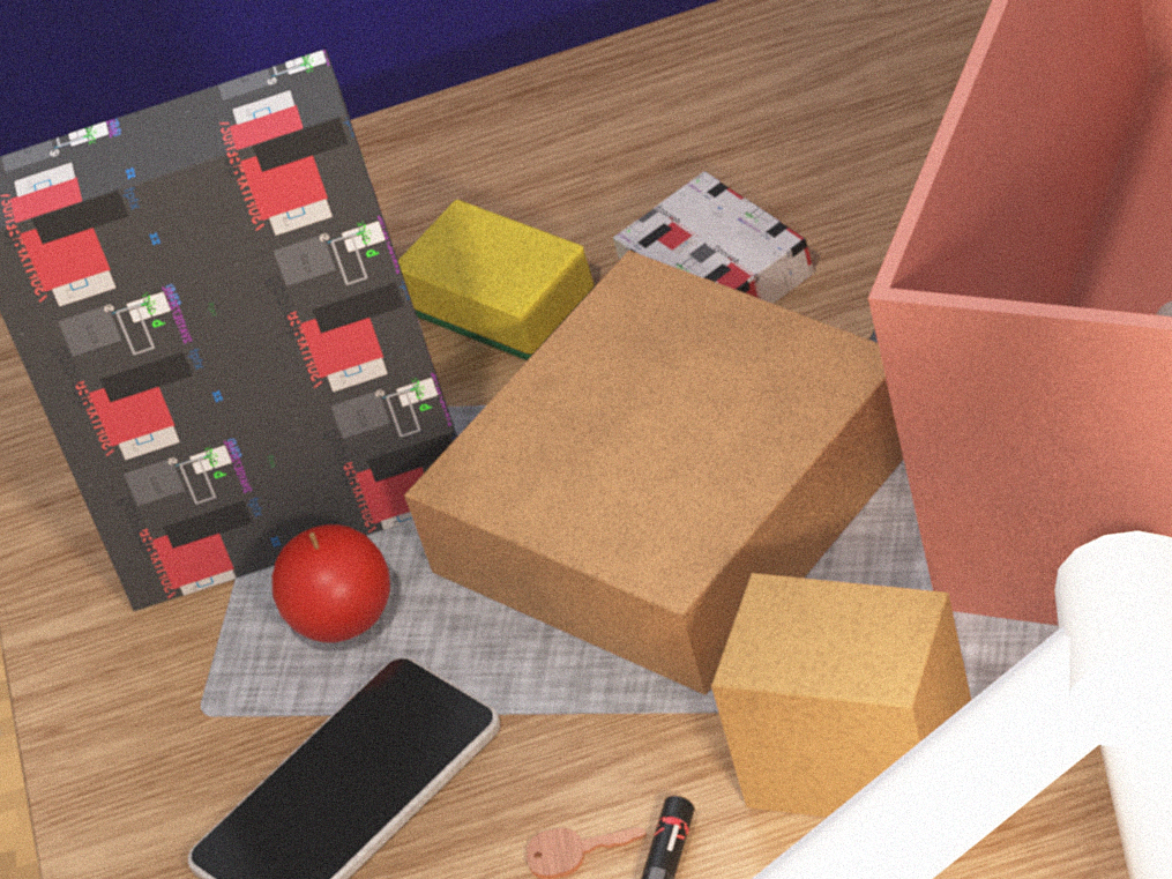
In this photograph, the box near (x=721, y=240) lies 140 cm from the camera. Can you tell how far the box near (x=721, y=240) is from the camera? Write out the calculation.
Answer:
Depth = 140.0 cm, as given
So the depth is 140.0 cm.
